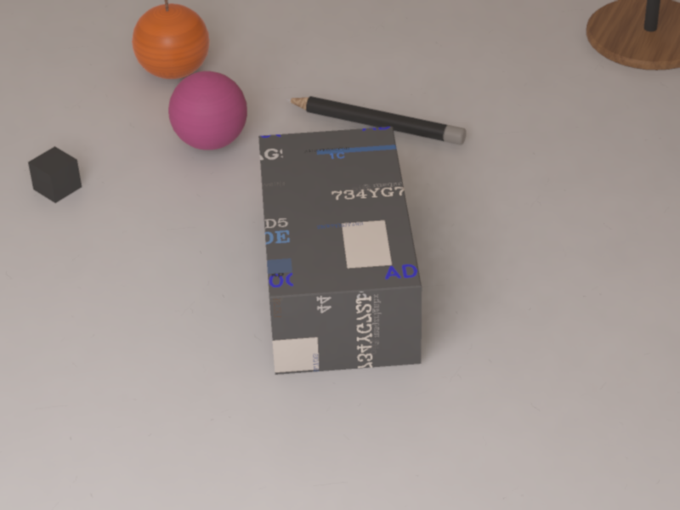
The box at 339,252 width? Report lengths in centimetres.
About 9.1 centimetres
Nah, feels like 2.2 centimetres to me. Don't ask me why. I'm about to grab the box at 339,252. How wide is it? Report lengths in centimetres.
About 9.1 centimetres
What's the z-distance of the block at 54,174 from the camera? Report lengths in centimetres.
About 108.6 centimetres
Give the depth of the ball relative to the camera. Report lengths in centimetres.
About 110.3 centimetres
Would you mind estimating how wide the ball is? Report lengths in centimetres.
About 5.6 centimetres
